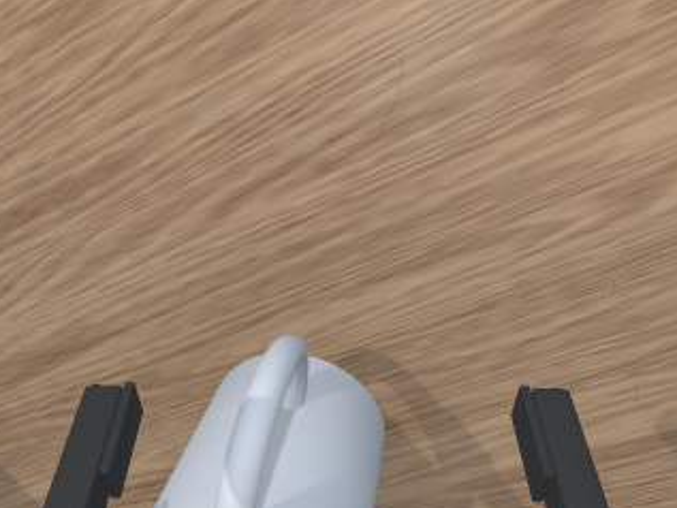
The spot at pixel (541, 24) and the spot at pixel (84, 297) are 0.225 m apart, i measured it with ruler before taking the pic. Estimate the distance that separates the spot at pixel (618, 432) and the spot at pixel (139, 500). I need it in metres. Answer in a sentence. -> It comes to 0.246 m.
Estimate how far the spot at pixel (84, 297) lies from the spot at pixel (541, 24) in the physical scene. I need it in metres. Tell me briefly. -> Straight line: 0.225 m.
